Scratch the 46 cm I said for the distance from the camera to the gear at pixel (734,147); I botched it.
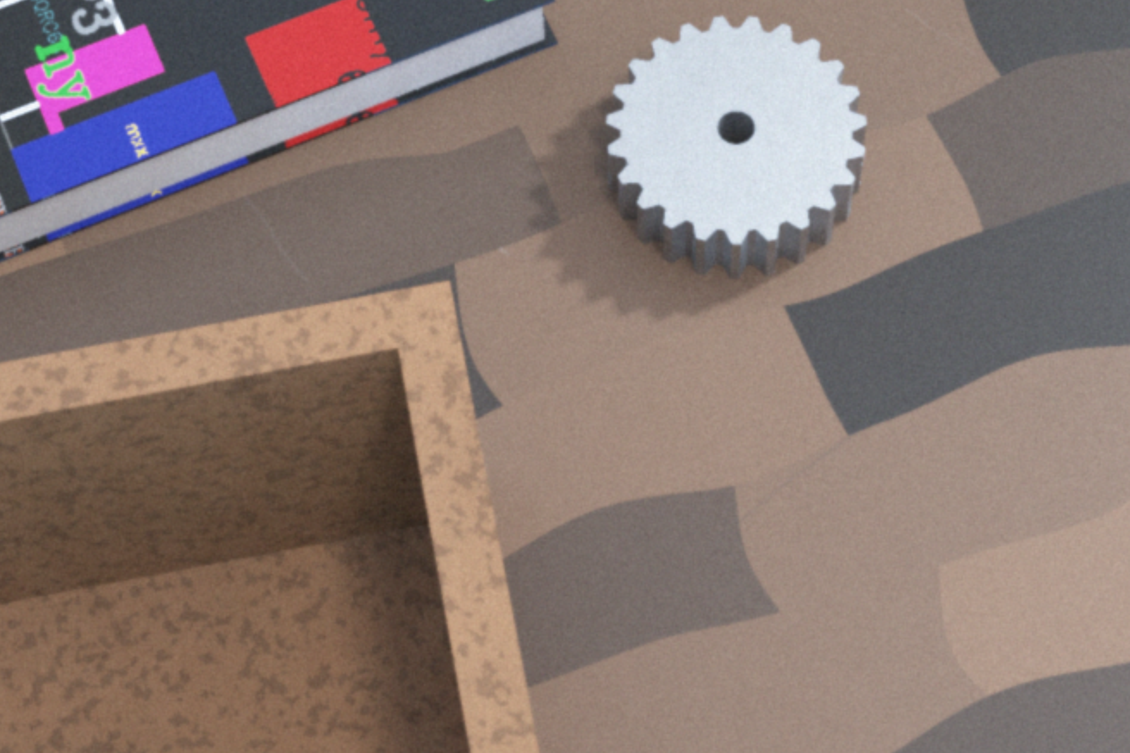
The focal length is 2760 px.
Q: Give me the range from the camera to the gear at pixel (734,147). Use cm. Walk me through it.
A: Actual size ≈ 4.5 cm
Opposite edges: (608, 148), (863, 148)
Size in pixels = 863 - 608 = 255 px
Distance = focal length * actual size / size in pixels = 2760 * 4.5 / 255 = 48.7 cm
